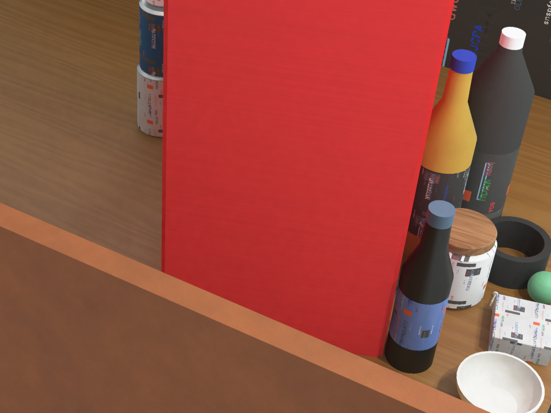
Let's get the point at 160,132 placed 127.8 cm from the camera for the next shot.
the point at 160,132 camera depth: 157.5 cm
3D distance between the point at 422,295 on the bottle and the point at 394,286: 3.9 cm
